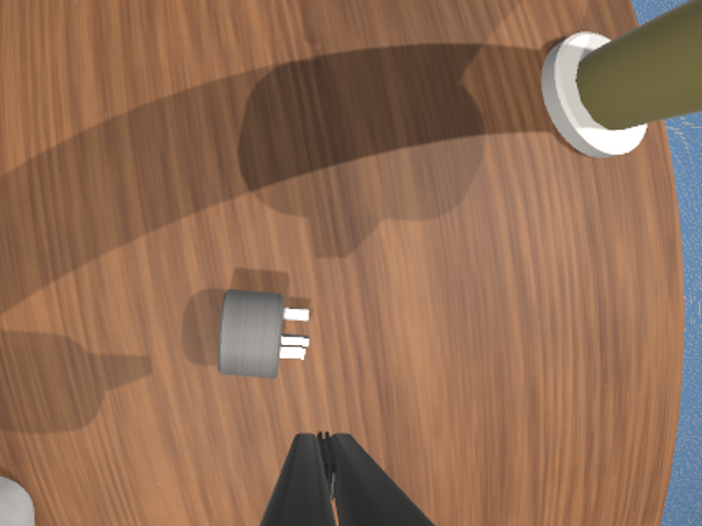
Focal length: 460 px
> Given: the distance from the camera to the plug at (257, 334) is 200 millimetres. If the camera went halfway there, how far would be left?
100 millimetres
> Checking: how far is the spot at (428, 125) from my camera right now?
approx. 248 millimetres
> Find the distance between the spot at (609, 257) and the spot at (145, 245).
approx. 281 millimetres
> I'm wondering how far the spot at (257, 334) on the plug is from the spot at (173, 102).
approx. 131 millimetres
